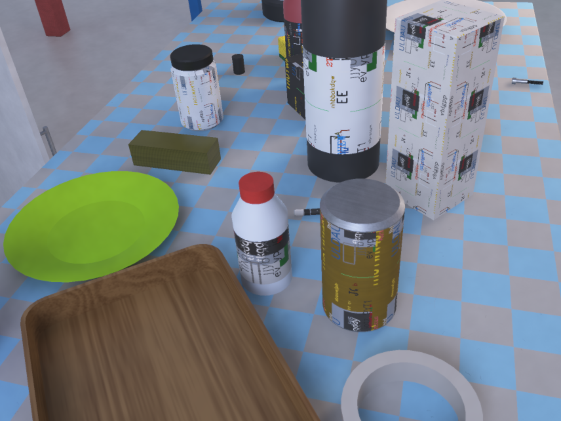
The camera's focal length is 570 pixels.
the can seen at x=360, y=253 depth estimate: 43.5 cm
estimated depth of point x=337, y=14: 54.7 cm
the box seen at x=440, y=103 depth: 52.8 cm
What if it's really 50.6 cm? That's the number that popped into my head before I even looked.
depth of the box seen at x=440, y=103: 52.8 cm
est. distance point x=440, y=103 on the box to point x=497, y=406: 26.5 cm
